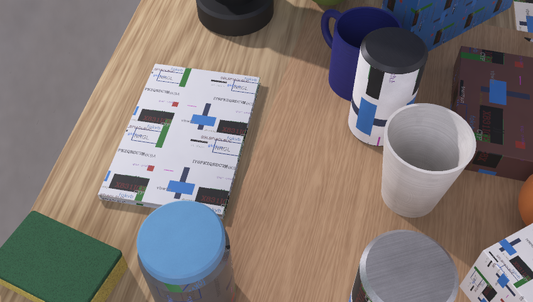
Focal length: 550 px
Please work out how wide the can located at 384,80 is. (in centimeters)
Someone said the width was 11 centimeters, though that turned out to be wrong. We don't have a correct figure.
approximately 6.3 centimeters
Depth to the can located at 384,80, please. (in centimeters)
approximately 53.8 centimeters
